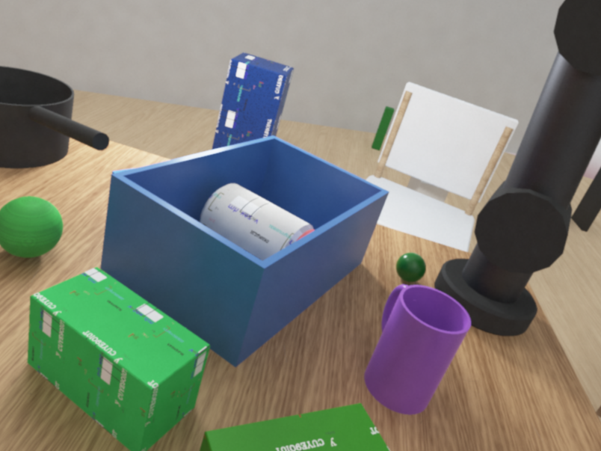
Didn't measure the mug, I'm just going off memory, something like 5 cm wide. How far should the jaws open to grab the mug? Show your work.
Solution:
Distance ≈ 48.2 cm
Endpoints: (382, 332), (447, 367)
Size in the image = √((447 - 382)² + (367 - 332)²) = 74 px
Focal length ≈ 500 px
Real size = distance · size in the image / focal length = 48.2 · 74 / 500 = 7.1 cm
